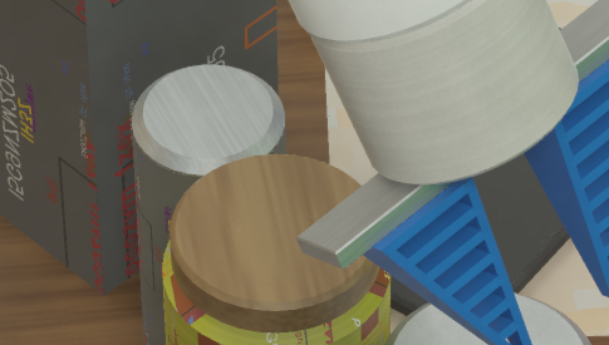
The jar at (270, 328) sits 1.46 m from the camera.
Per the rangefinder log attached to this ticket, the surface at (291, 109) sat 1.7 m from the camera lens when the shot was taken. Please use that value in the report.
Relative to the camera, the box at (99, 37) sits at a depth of 1.54 m.
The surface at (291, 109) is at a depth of 1.7 m.
